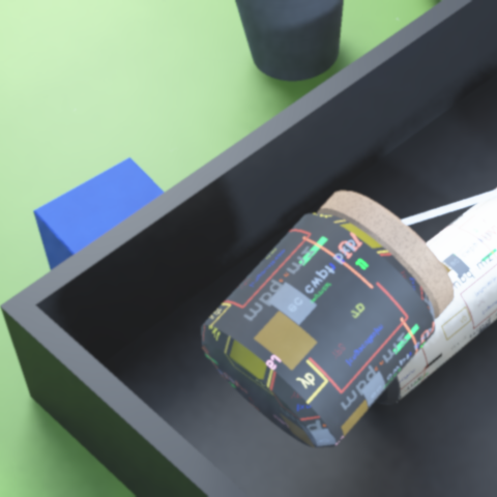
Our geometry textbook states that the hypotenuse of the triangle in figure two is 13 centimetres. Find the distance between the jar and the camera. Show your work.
True size ≈ 7.9 cm
Edges: (266, 258), (396, 375)
Size in pixels = √((396 − 266)² + (375 − 258)²) = 175 px
Focal length ≈ 1600 px
Distance from the camera = focal length × true size ÷ size in pixels = 1600 × 7.9 ÷ 175 = 72.2 cm
